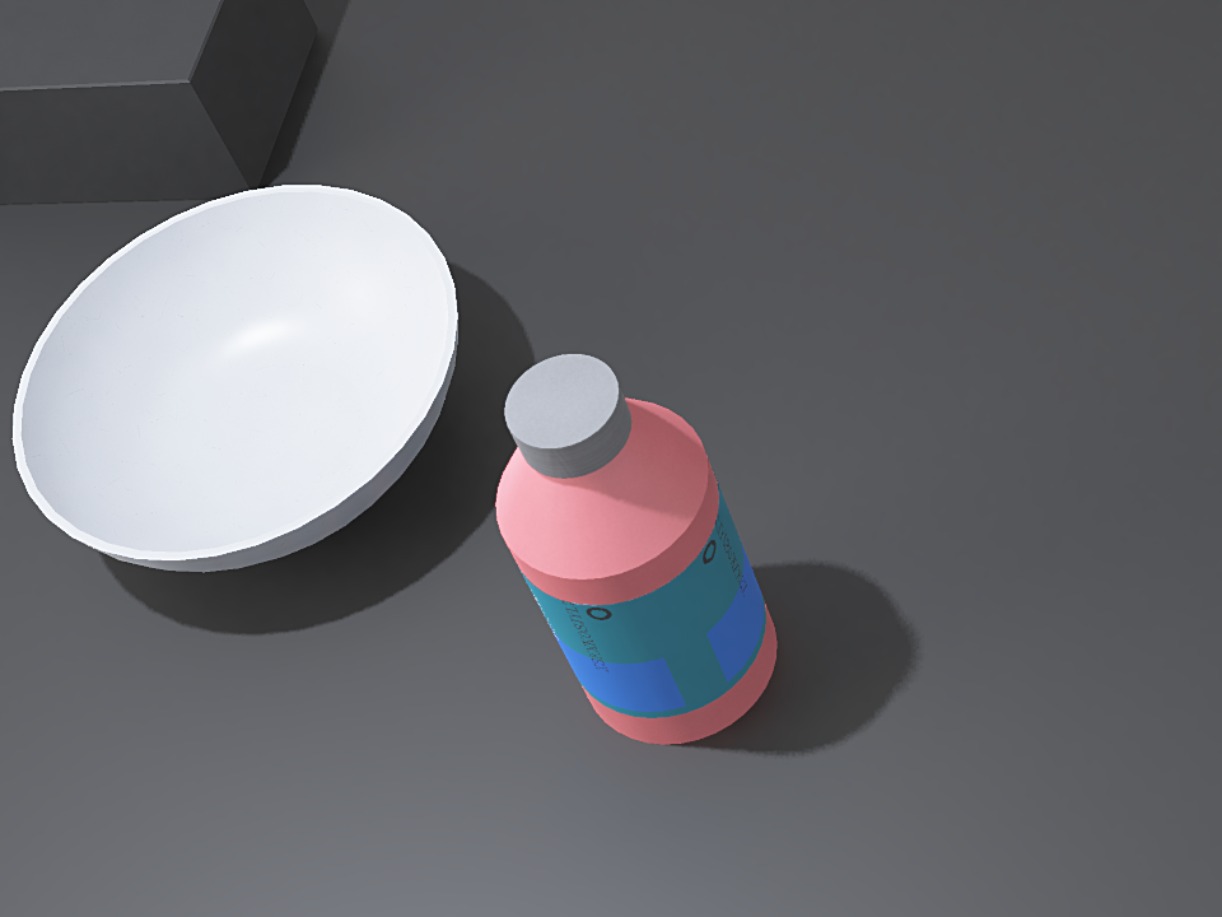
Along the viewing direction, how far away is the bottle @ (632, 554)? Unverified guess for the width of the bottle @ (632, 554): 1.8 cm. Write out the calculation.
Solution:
Real span: about 5.6 cm
Endpoints: (533, 594), (723, 499)
Apparent span = sqrt((723 - 533)^2 + (594 - 499)^2) = 212 px
Focal length: about 2410 px
Depth = focal length * real span / apparent span = 2410 * 5.6 / 212 = 63.7 cm
